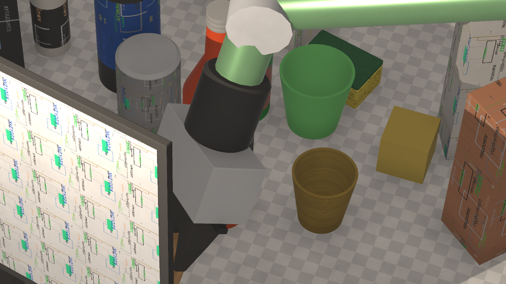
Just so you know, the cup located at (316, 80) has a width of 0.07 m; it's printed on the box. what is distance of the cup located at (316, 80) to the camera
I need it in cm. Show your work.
Real size ≈ 7.0 cm, as given
Edge pixels: (280, 79), (345, 102)
Size in the image = sqrt((345 - 280)^2 + (102 - 79)^2) = 69 px
Focal length ≈ 1500 px
Distance = focal length * real size / size in the image = 1500 * 7.0 / 69 = 152.2 cm
